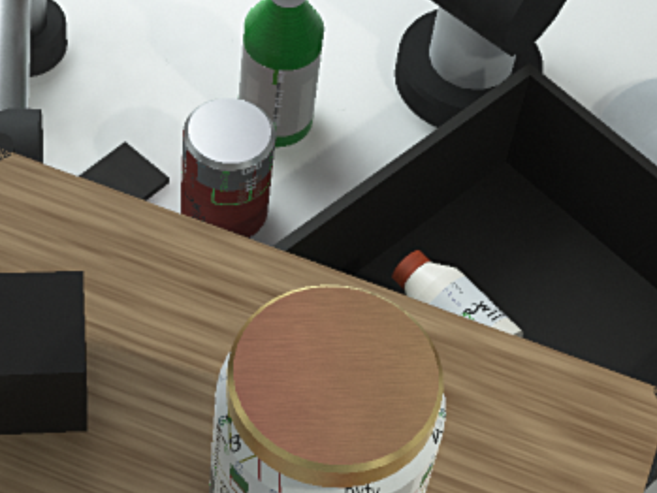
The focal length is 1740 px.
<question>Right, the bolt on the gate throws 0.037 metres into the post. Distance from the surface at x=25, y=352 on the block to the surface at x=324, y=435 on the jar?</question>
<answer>around 0.133 metres</answer>
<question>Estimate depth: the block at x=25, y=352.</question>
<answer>around 0.66 metres</answer>
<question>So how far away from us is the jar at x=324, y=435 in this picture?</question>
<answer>around 0.596 metres</answer>
